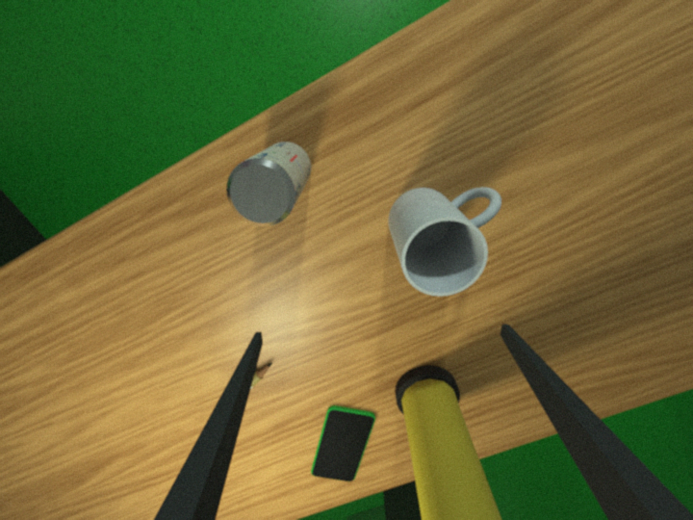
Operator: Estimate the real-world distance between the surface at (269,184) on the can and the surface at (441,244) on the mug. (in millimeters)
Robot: 226 millimetres
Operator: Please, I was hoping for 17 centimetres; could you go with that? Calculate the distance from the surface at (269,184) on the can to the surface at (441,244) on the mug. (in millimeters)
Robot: 226 millimetres
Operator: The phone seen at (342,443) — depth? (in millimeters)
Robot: 553 millimetres
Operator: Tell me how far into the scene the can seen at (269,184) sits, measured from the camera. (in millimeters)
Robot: 268 millimetres
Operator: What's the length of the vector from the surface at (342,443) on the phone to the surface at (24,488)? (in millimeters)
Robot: 559 millimetres
